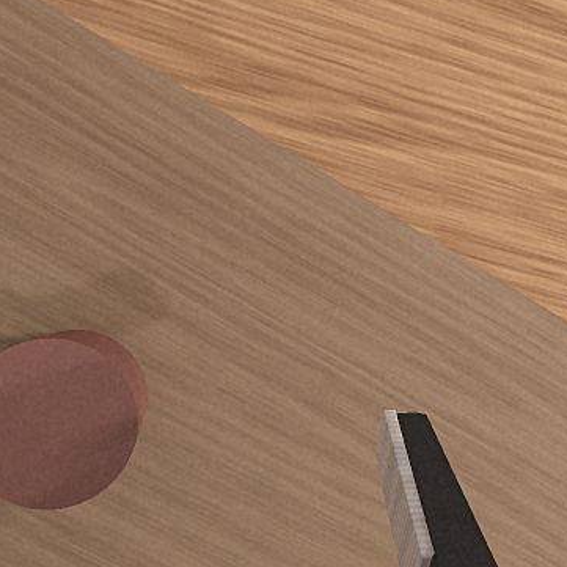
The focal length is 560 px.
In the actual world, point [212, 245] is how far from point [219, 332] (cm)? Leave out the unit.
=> 2.4
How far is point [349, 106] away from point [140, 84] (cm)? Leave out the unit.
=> 5.8
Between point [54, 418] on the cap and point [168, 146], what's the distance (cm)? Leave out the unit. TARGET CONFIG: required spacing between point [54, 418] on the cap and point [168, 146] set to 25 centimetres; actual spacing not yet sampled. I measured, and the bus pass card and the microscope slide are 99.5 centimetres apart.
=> 7.7
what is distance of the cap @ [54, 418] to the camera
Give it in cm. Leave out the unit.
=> 11.6
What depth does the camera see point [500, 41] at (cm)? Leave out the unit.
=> 17
